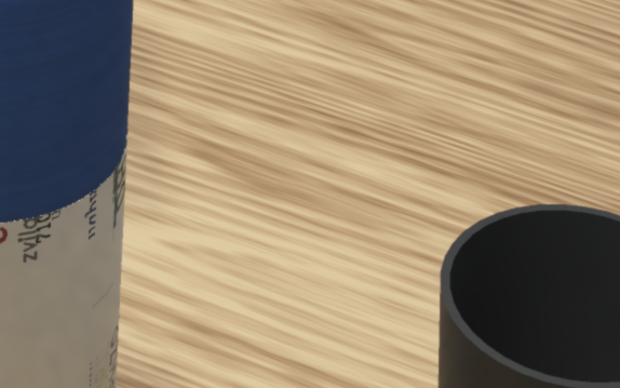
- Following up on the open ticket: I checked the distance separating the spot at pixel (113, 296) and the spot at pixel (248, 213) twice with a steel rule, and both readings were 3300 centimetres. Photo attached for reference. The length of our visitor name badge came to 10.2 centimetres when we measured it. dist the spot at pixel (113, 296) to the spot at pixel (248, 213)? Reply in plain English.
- 3300 centimetres can't be right. It looks like about 20 centimetres.
